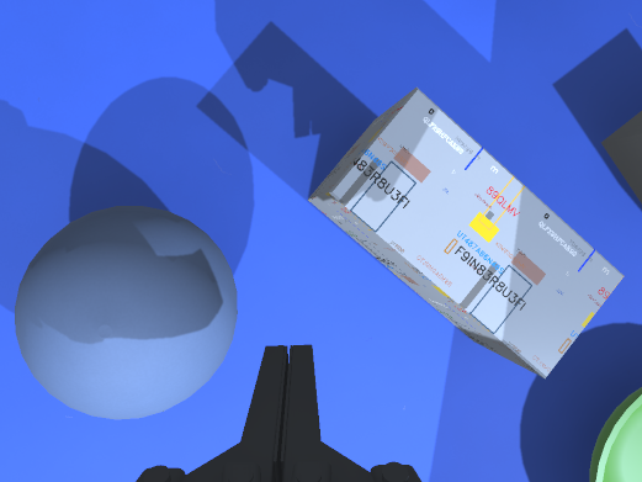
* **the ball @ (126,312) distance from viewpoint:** 13 centimetres.
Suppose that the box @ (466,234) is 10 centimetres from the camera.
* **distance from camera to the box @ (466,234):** 10 centimetres.
